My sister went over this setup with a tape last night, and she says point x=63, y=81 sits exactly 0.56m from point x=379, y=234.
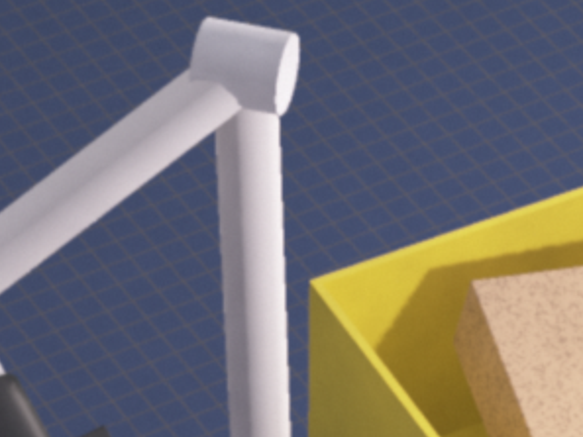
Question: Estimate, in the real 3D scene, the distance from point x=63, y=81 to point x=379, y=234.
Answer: 0.56m

